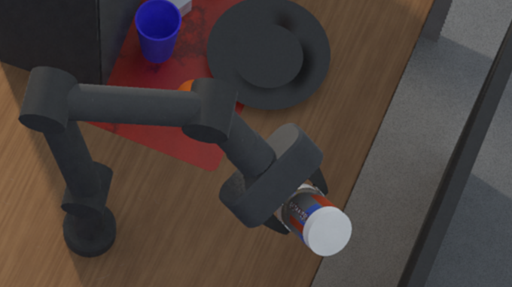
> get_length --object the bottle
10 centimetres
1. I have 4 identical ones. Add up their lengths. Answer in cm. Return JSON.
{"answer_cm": 40}
